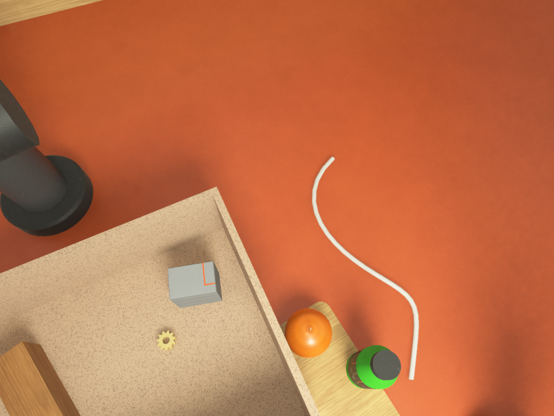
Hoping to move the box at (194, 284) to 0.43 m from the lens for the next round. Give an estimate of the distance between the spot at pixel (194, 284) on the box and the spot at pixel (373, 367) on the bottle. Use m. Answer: 0.24 m
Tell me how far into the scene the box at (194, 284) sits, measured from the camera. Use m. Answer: 0.52 m
